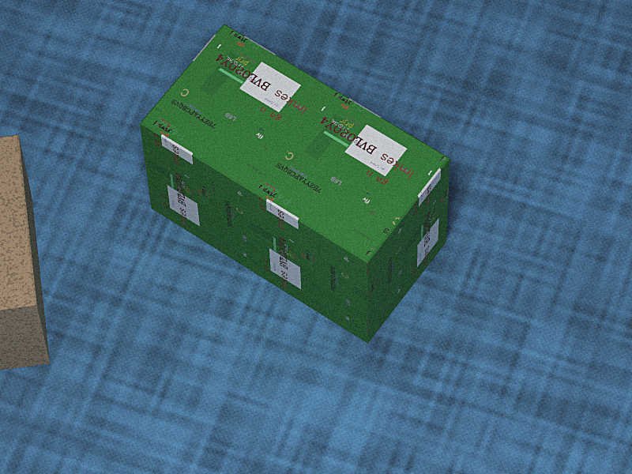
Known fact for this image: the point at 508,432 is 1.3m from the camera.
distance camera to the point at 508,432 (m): 1.3
